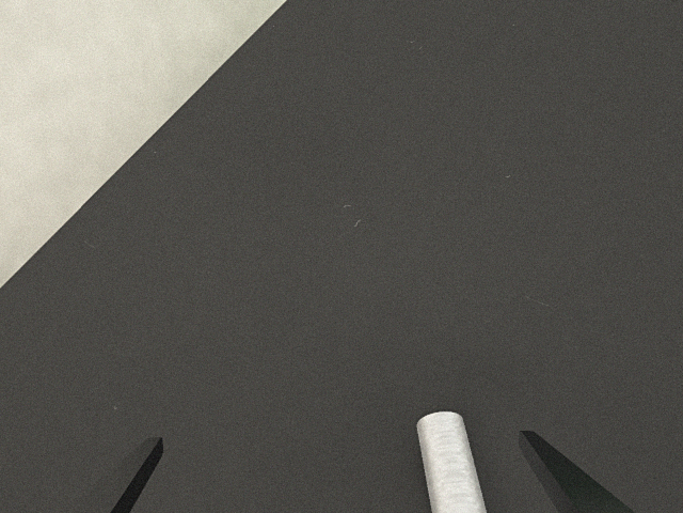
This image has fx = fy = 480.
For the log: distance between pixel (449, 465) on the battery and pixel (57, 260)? Approx. 0.261m
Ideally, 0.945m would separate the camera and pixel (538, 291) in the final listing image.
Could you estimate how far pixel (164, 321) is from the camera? Approx. 0.255m
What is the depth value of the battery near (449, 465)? Approx. 0.17m
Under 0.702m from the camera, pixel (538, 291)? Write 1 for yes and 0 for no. 1
